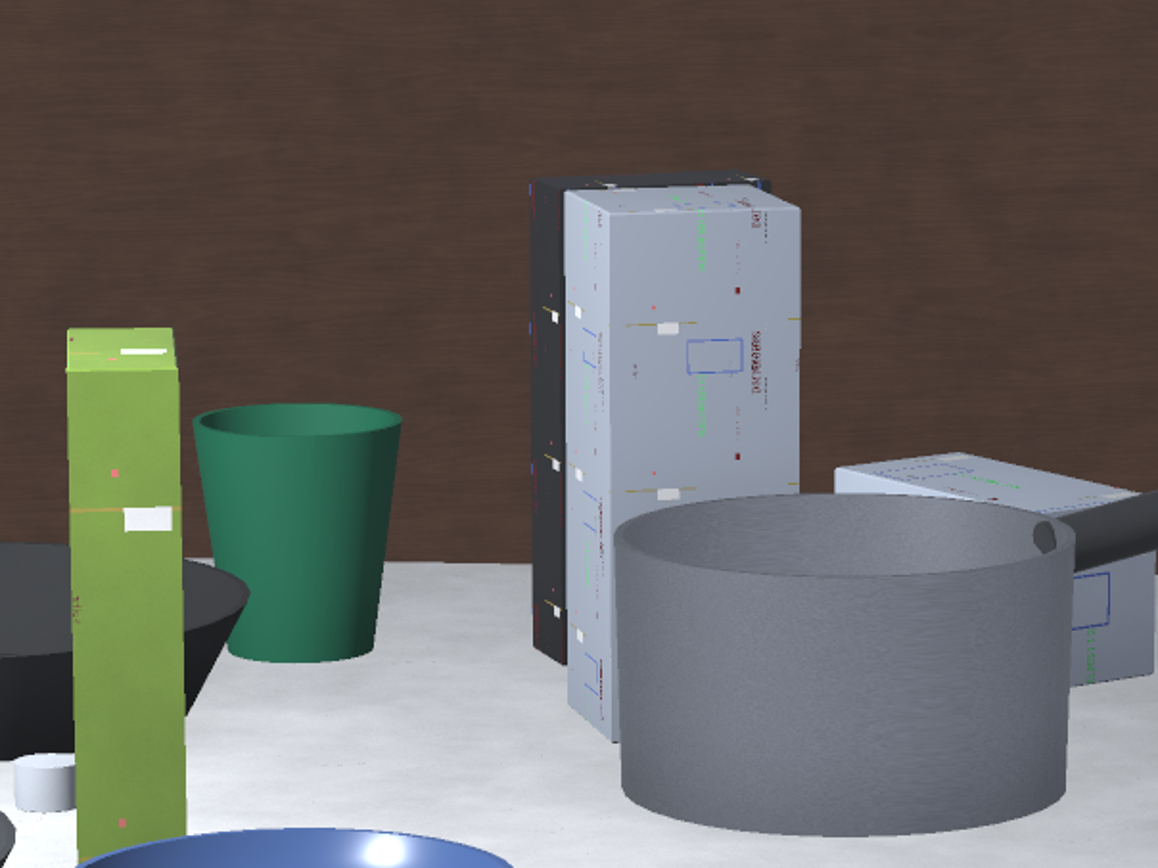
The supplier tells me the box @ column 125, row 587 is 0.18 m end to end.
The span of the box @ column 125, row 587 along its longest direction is 0.18 m.
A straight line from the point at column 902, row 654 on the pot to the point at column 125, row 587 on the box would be 0.28 m long.
